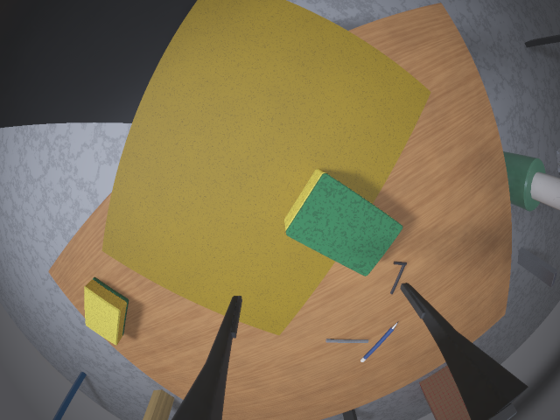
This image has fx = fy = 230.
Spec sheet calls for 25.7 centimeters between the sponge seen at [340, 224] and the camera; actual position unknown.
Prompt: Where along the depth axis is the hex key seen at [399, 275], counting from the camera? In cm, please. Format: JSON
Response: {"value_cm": 25.9}

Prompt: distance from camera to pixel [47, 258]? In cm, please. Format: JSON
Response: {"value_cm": 114.1}

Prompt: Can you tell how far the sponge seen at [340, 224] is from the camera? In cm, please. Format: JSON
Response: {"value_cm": 19.9}

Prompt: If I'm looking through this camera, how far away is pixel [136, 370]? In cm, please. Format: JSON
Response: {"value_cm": 150.7}

